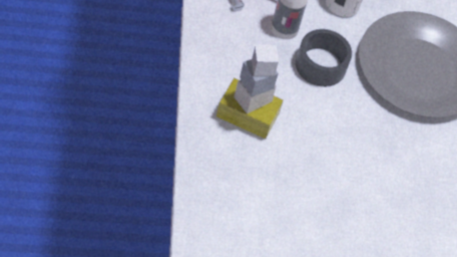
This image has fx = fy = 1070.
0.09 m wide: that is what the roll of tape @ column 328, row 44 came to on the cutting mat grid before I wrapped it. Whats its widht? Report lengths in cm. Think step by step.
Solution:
Real size = 9.0 cm (from the question)
No estimate is needed, so the answer is 9.0 cm.
